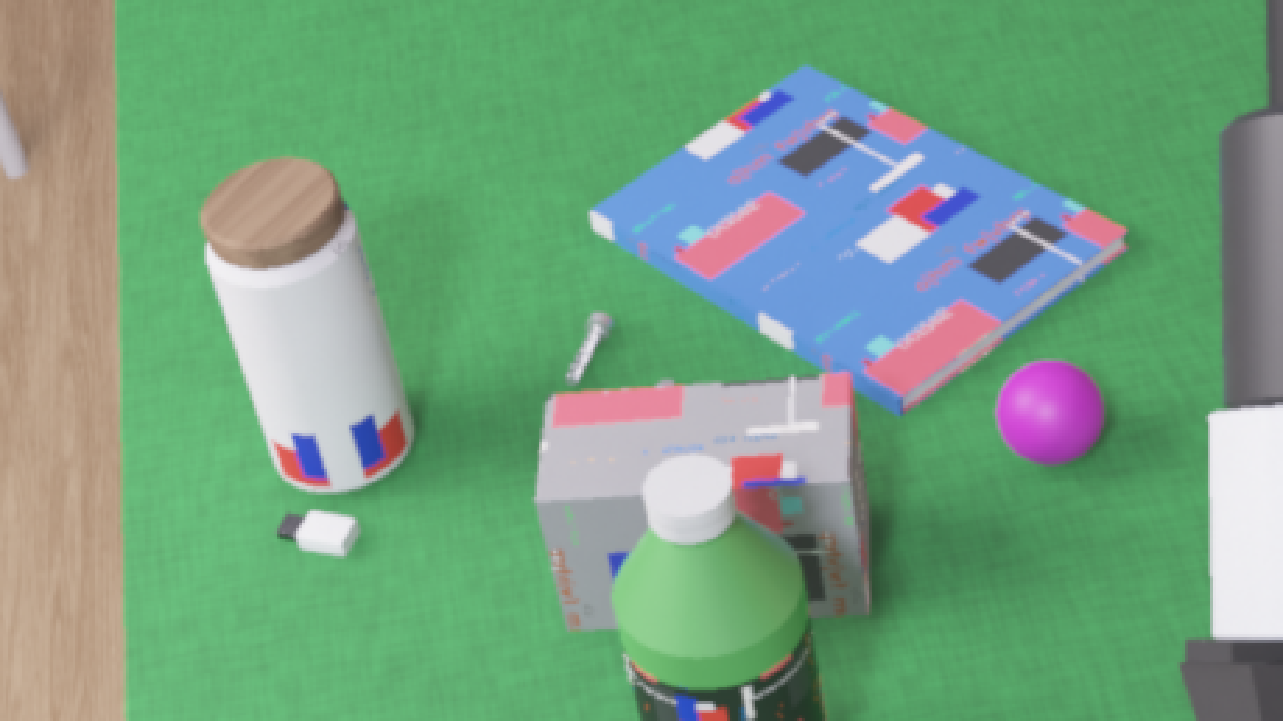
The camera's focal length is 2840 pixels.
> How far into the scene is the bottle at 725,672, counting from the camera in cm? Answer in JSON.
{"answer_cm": 98}
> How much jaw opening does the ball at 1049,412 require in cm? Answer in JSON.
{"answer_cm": 4.1}
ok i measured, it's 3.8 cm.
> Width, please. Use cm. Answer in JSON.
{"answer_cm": 3.8}
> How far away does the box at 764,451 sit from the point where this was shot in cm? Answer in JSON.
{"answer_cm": 102.6}
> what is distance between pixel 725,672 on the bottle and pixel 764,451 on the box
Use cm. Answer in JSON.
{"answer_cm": 13.4}
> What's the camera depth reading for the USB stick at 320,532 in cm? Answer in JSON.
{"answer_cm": 113.8}
